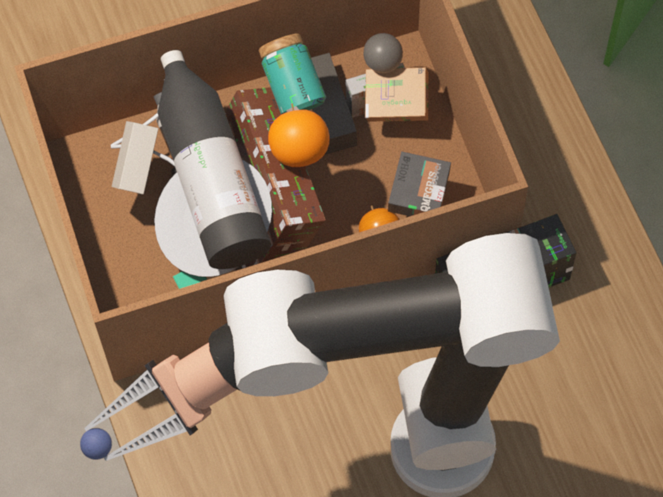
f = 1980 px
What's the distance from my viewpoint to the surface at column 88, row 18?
3.01 m
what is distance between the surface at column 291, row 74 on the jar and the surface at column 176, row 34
0.18 m
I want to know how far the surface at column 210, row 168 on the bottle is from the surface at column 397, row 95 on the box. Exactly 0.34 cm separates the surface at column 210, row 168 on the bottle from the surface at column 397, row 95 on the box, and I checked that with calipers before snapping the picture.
It looks closer to 0.34 m, so I'd double-check that 0.34 cm.
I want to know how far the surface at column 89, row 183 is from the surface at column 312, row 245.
0.34 m
